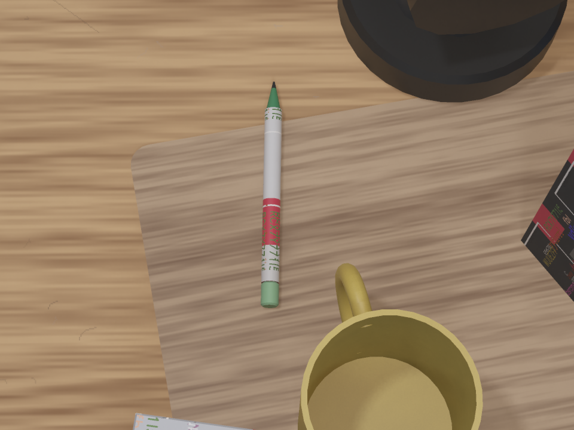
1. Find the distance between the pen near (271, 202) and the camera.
about 82 centimeters
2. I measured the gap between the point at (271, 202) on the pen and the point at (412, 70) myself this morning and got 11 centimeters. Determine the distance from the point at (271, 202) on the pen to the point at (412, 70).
11 centimeters
